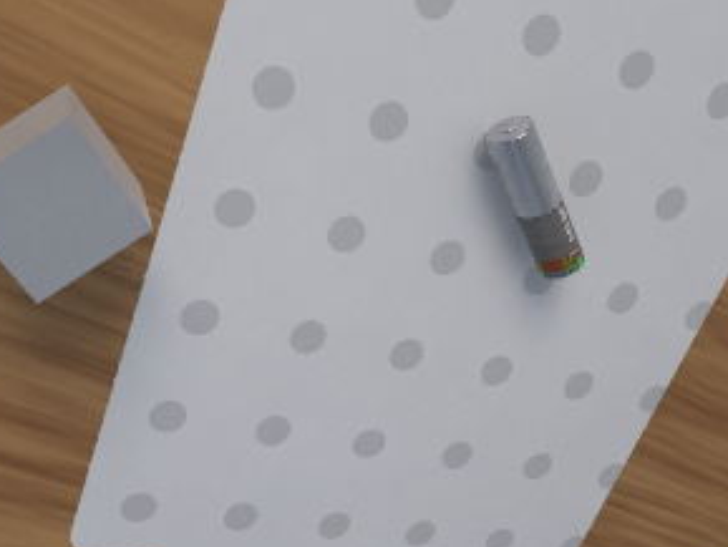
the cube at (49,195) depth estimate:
22.4 cm
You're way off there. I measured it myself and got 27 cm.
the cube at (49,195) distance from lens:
27 cm
